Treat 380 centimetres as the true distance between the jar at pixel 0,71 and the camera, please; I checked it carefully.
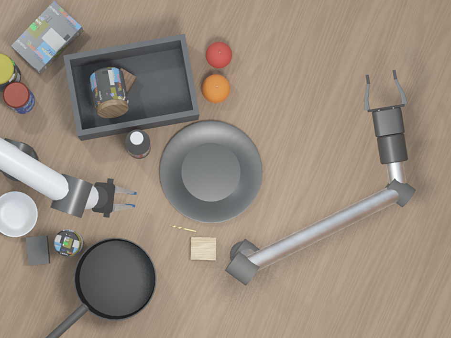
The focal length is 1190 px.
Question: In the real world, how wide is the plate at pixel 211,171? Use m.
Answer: 0.34 m

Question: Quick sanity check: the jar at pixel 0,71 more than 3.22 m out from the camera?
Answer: Yes

